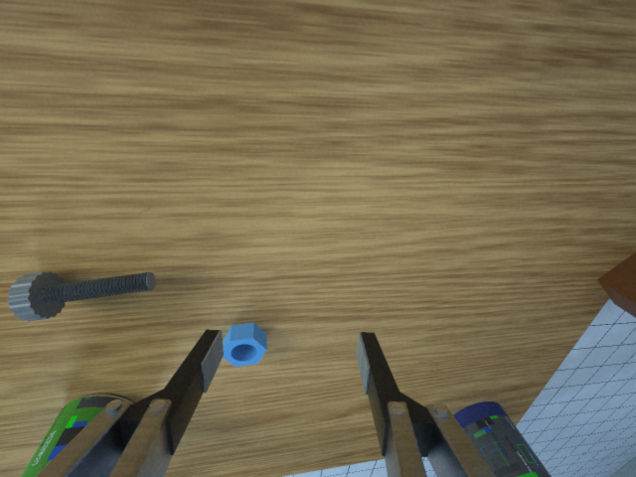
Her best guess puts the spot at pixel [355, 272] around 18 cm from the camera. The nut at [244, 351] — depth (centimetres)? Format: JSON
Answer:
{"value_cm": 19.8}
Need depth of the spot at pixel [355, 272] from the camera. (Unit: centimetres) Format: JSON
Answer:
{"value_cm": 18.6}
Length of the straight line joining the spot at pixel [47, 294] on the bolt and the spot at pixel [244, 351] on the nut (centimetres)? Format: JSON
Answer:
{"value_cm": 11.3}
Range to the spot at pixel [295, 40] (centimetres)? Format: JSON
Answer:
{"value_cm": 11.8}
